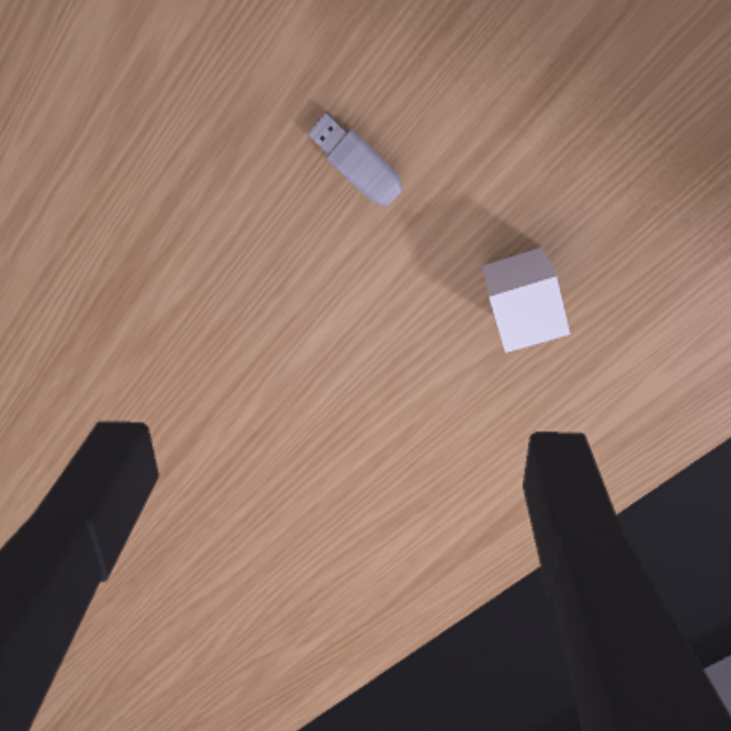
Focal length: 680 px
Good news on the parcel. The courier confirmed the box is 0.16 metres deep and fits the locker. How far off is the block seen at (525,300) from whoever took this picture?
~0.289 metres.
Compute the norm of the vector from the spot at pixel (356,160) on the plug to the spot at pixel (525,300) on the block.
~0.093 metres.
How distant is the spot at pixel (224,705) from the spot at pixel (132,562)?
~0.156 metres.
